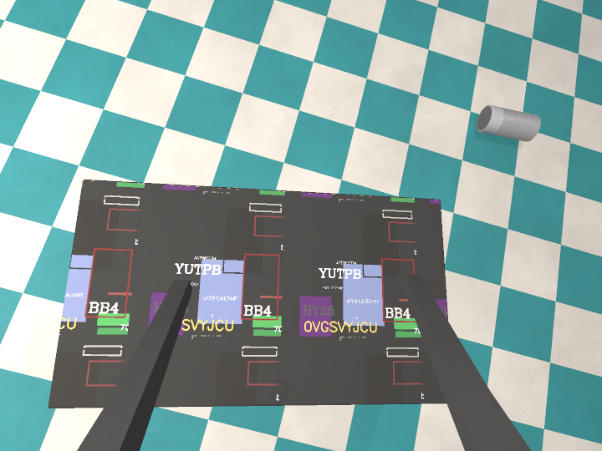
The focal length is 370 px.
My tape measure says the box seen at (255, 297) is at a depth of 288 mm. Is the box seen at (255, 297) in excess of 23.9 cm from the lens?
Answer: Yes
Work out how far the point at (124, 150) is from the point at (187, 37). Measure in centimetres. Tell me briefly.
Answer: Straight line: 16.7 cm.
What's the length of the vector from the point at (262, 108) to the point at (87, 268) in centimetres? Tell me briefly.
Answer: 27.7 cm
